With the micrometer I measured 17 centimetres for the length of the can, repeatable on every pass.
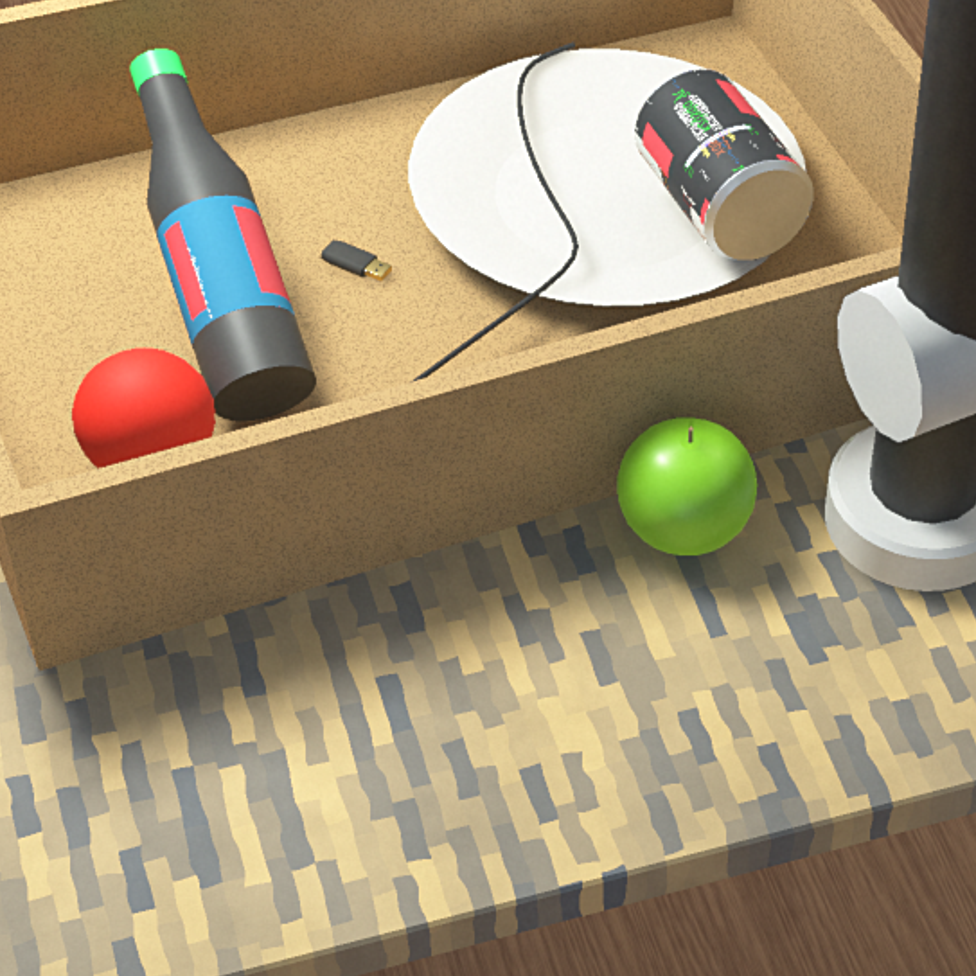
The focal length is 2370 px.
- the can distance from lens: 193 centimetres
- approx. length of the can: 17 centimetres
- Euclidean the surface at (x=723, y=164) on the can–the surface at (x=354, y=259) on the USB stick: 32 centimetres
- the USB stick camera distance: 199 centimetres
